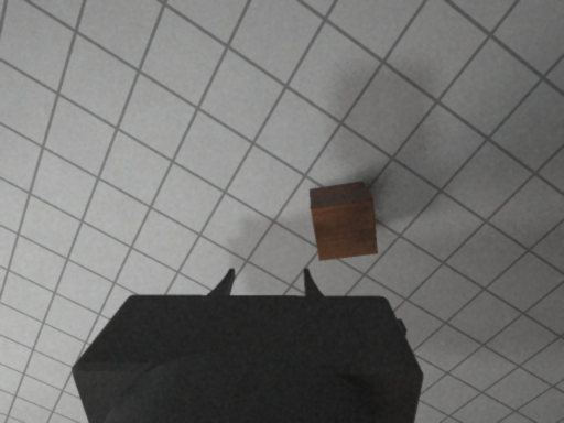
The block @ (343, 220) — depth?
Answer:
0.154 m
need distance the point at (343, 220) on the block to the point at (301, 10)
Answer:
0.103 m
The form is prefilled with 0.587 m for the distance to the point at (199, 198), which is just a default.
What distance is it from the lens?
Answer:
0.188 m
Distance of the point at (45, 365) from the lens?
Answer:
0.258 m
